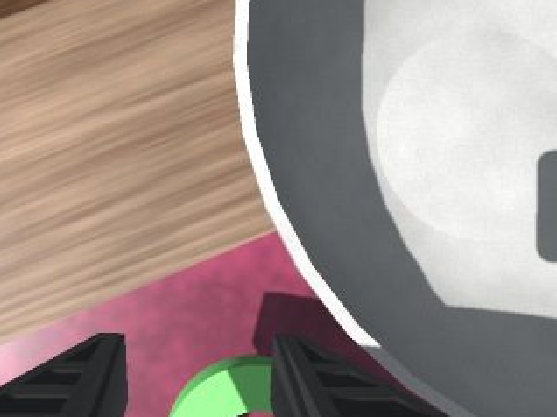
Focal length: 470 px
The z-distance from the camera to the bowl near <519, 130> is 19.5 centimeters.
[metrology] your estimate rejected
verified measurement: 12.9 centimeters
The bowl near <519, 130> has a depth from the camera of 12.9 centimeters.
